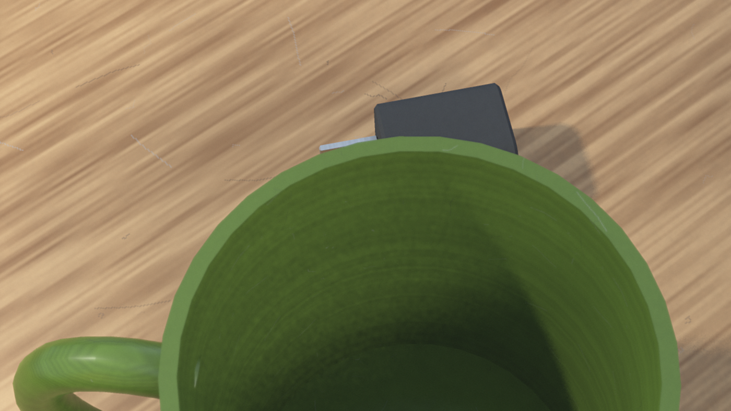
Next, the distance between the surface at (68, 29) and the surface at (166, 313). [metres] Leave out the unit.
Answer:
0.094
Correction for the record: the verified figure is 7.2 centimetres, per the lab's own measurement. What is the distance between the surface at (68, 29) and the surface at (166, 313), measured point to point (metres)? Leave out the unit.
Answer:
0.072
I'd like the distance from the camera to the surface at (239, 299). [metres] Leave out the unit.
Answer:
0.175
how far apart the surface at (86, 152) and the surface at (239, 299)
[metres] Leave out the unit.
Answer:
0.092
